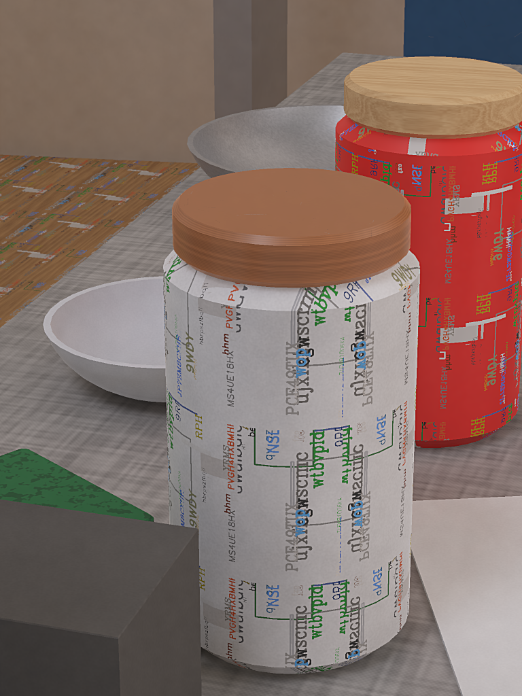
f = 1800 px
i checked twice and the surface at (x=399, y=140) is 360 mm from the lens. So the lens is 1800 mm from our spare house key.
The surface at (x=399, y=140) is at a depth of 360 mm.
